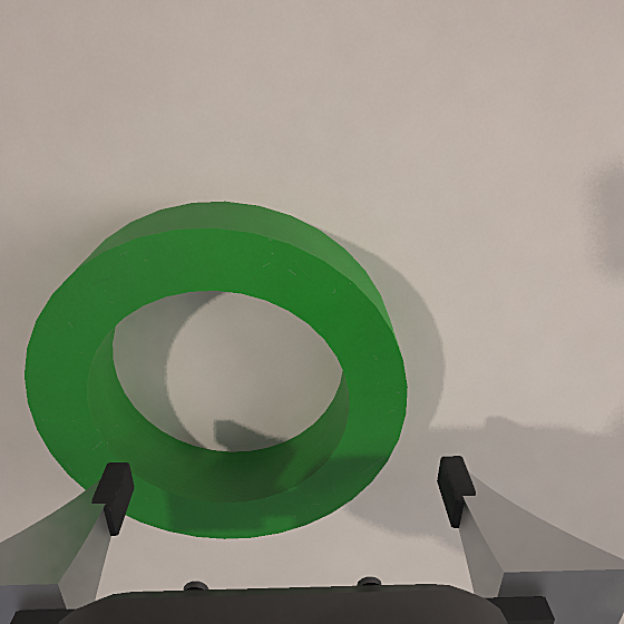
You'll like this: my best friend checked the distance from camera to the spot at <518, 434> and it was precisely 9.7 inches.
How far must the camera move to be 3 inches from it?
6.7 inches
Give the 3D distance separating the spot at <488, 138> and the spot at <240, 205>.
3.5 inches
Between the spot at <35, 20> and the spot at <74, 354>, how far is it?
4.2 inches
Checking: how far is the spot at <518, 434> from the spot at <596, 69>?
6 inches
